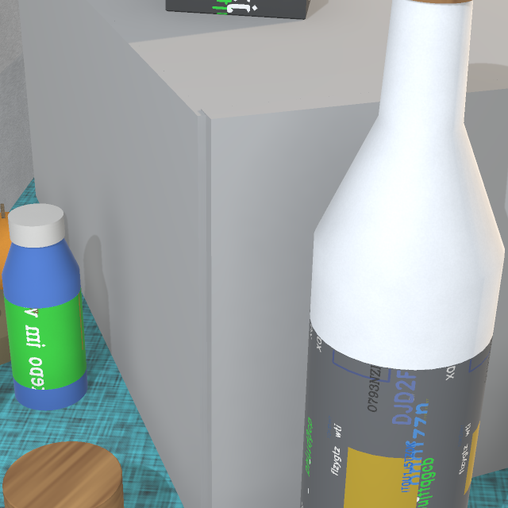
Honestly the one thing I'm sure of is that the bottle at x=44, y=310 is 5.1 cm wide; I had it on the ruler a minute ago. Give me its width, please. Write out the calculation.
Actual span = 5.1 cm (as stated)
There's nothing to calculate: the width is 5.1 cm.
